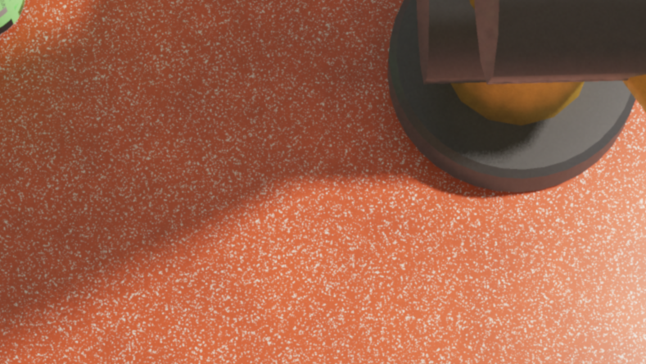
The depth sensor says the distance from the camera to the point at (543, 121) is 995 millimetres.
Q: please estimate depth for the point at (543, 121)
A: 995 millimetres
